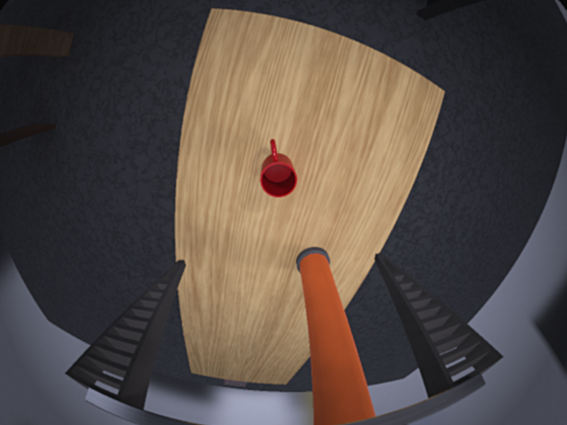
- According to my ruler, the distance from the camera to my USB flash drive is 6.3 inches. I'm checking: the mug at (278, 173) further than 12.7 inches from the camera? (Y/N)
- Y.
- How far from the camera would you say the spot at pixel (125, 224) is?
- 59.9 inches.
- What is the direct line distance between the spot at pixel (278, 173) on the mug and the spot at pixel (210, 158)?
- 5.8 inches.
